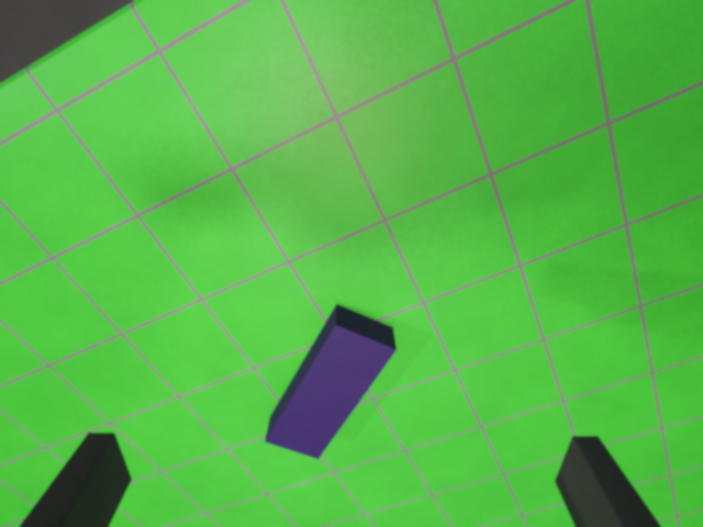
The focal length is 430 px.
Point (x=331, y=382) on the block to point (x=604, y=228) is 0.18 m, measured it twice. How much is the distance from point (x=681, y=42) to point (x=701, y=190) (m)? around 0.079 m
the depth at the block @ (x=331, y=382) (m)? around 0.26 m
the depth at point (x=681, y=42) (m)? around 0.193 m
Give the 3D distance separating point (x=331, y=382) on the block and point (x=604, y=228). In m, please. 0.18 m
